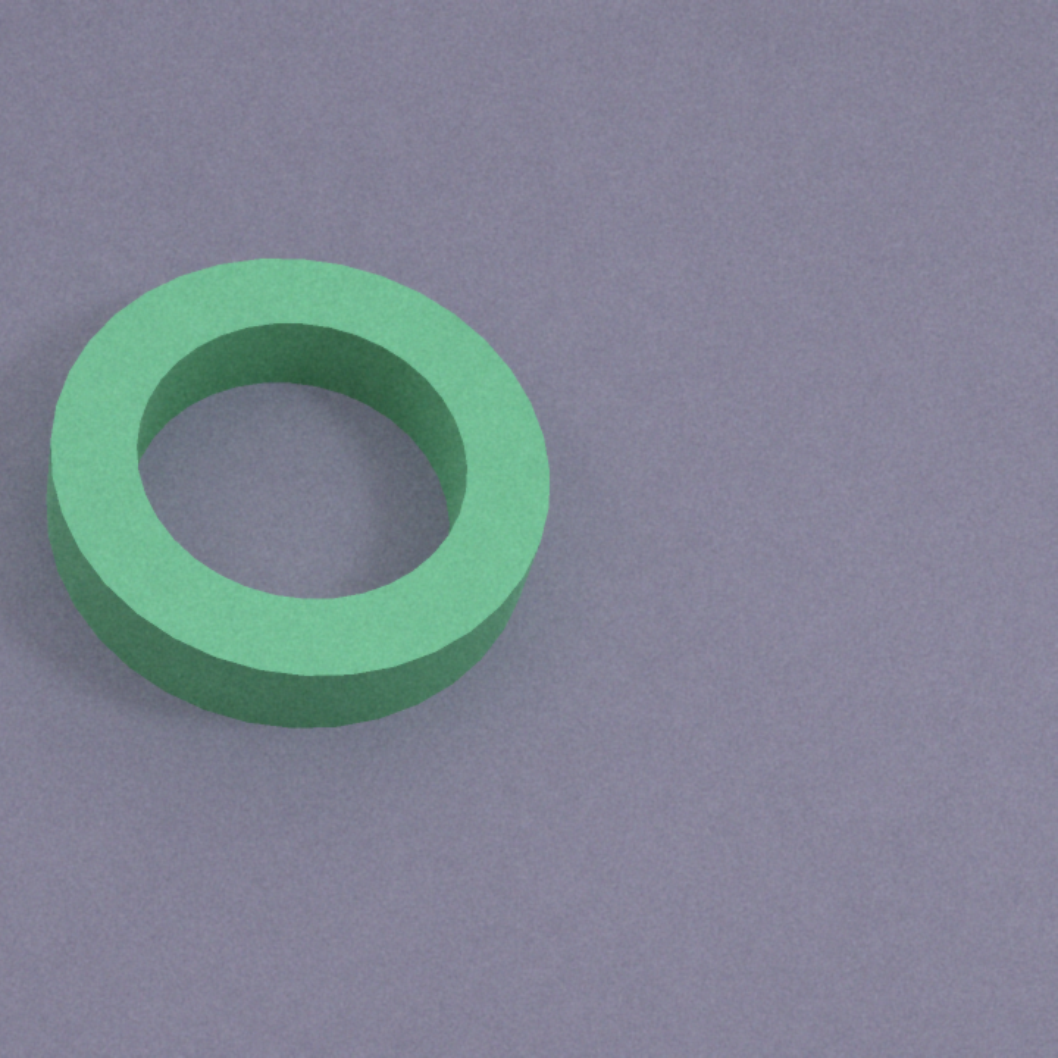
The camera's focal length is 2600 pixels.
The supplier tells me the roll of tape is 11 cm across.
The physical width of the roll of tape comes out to 11 cm.
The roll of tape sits 55 cm from the camera.
